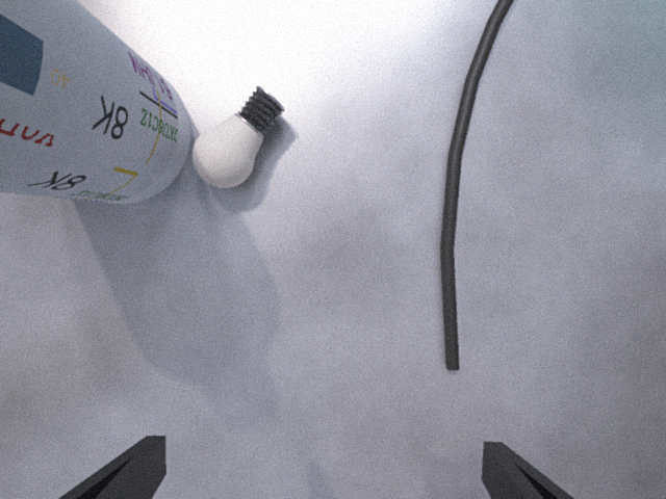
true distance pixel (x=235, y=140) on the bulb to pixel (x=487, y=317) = 6 in
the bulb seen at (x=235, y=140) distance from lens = 7 in
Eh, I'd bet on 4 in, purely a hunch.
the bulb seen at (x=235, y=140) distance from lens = 7 in
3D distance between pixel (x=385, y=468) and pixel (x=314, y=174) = 6 in
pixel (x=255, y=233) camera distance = 8 in
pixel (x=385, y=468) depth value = 8 in
